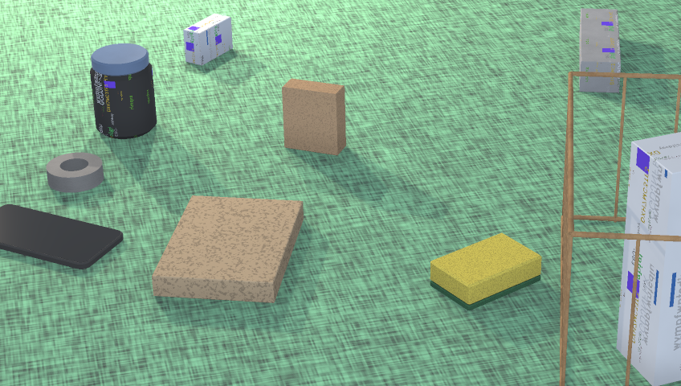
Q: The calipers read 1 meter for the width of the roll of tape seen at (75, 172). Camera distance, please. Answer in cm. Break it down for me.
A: 1 meter can't be right, so I'll go by the picture.
True size: about 6.0 cm
Edge pixels: (47, 175), (102, 169)
Apparent size = sqrt((102 - 47)^2 + (175 - 169)^2) = 55 px
Focal length: about 1510 px
Distance = focal length * true size / apparent size = 1510 * 6.0 / 55 = 164.7 cm
